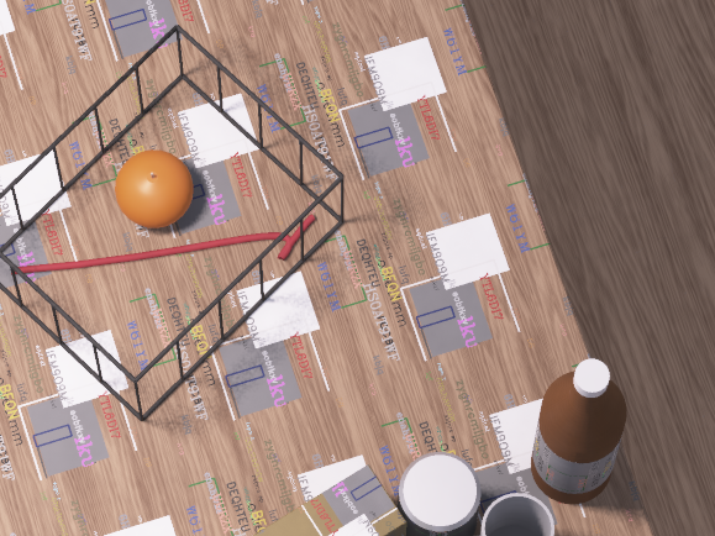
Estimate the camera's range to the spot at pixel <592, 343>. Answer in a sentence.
It's roughly 14.8 ft from the lens.
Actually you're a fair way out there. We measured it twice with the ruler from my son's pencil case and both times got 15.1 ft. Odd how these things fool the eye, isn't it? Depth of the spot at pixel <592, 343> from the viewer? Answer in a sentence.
The answer is 15.1 ft.
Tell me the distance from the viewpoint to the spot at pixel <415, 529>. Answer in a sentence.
The depth is 11.6 ft.
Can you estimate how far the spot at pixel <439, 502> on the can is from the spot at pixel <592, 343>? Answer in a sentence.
It comes to 3.6 ft.
